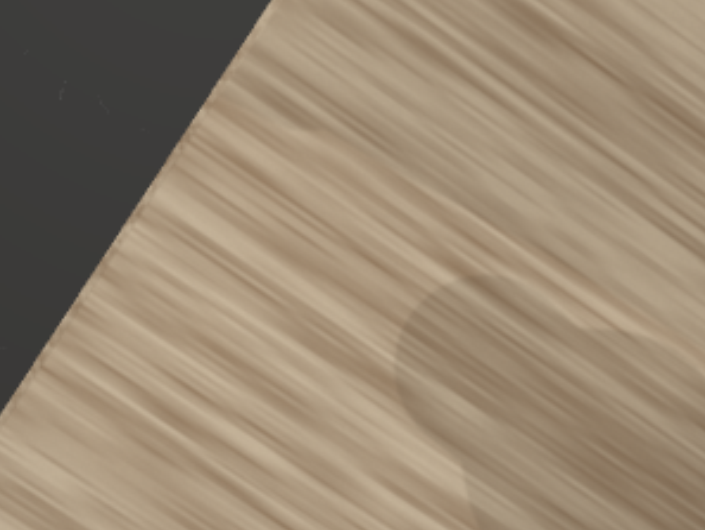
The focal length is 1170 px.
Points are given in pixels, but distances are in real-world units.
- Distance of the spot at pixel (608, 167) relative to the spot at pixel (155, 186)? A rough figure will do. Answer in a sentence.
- The vector from the spot at pixel (155, 186) to the spot at pixel (608, 167) has a length of 8 cm.
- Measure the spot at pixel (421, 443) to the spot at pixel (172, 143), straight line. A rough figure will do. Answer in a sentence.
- The Euclidean distance from the spot at pixel (421, 443) to the spot at pixel (172, 143) measures 94 cm.
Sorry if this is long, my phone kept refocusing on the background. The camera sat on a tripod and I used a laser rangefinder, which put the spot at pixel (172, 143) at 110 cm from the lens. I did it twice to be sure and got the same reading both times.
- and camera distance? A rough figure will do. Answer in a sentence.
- Along the camera's viewing axis, the spot at pixel (172, 143) is 110 cm out.
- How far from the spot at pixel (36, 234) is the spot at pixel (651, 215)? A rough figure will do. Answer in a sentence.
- A straight line from the spot at pixel (651, 215) to the spot at pixel (36, 234) would be 96 cm long.
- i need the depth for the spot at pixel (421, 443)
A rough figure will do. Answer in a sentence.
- The spot at pixel (421, 443) is at a depth of 22 cm.
